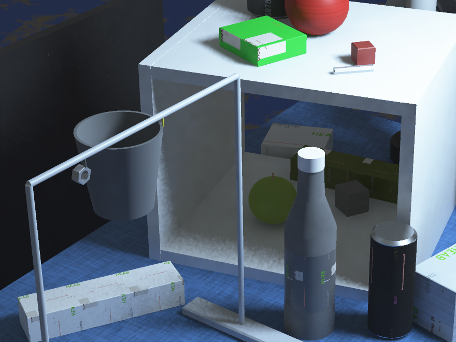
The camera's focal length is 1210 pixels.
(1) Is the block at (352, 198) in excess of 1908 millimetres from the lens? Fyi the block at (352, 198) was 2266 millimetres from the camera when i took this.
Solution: yes
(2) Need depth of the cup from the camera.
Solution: Depth: 1629 millimetres.
